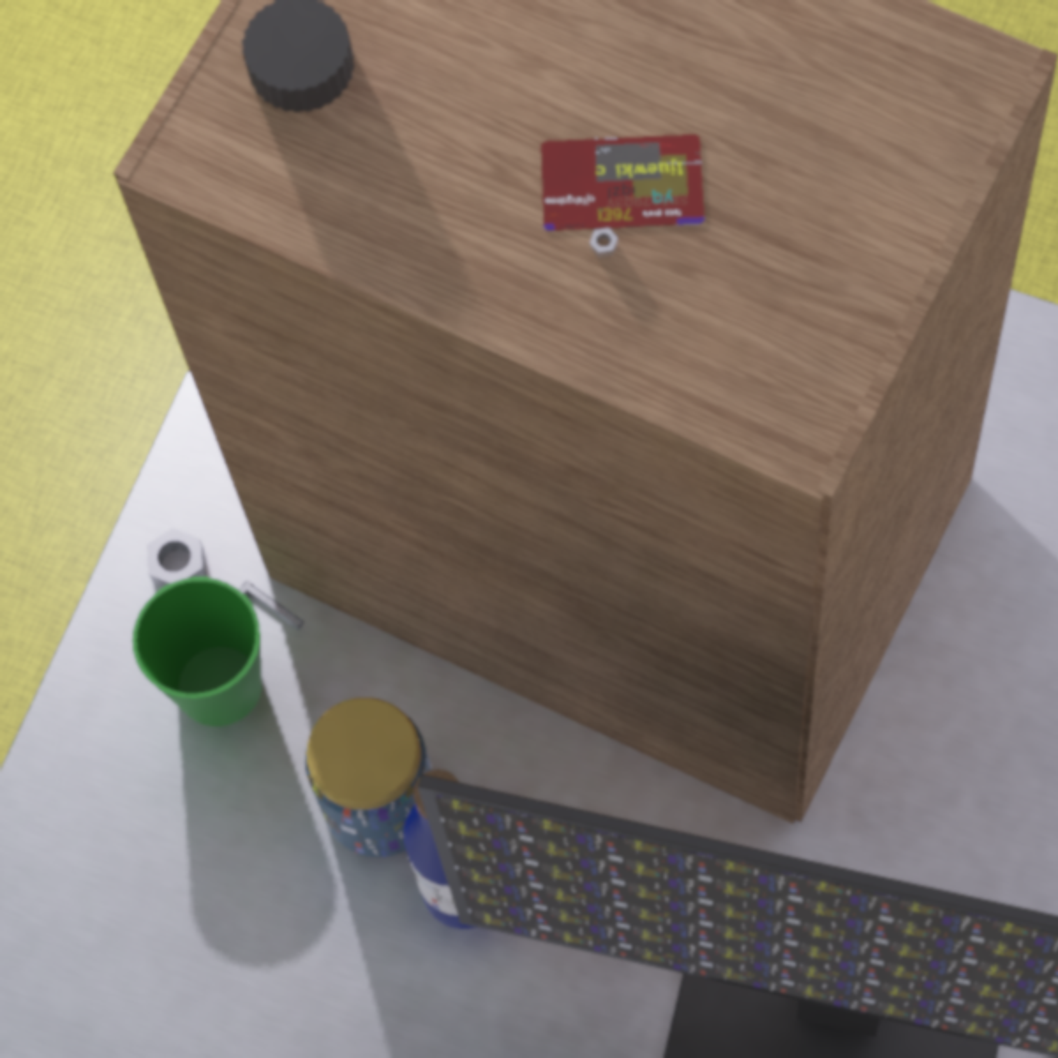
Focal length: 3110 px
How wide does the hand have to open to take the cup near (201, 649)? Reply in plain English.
For the cup near (201, 649), the width is 0.11 metres.
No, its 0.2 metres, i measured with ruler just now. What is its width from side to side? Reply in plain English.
The physical width of the cup near (201, 649) comes out to 0.2 metres.
